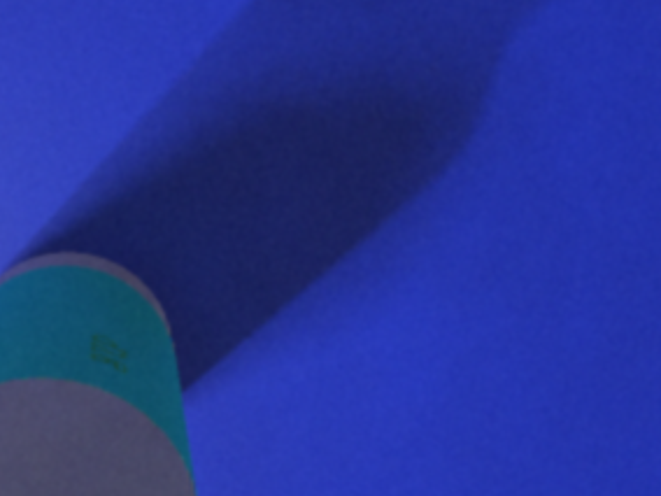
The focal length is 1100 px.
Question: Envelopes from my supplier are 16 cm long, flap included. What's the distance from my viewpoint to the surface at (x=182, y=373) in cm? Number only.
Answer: 29.9

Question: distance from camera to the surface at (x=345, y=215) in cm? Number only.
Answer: 29.8

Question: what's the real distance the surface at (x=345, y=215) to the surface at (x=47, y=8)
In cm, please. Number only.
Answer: 9.6

